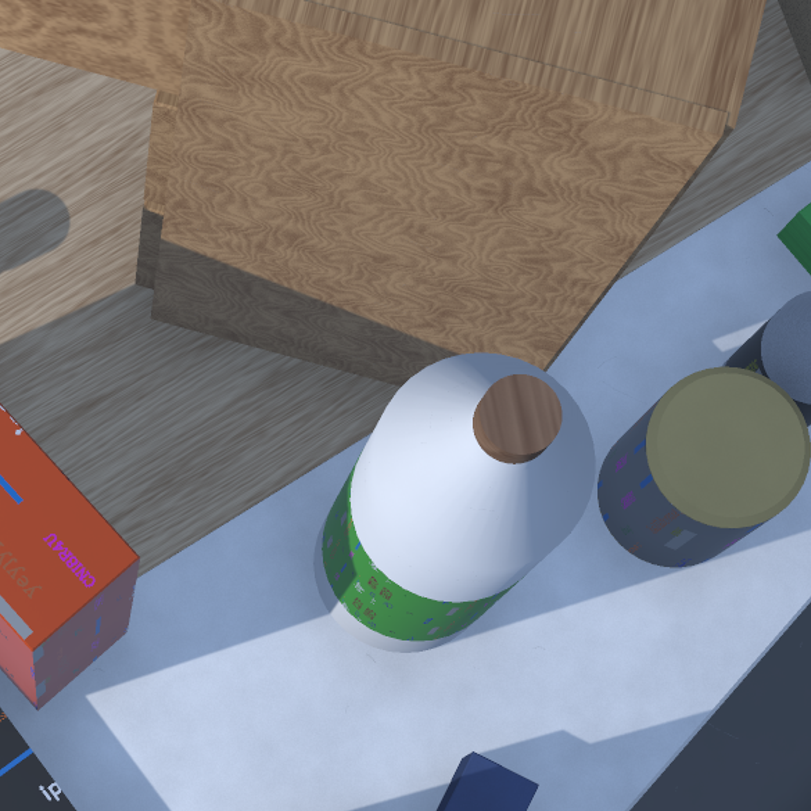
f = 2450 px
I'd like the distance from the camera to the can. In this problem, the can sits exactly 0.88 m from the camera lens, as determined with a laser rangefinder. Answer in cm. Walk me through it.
Distance from the camera ≈ 88.0 cm (given)
Answer: 88.0 cm
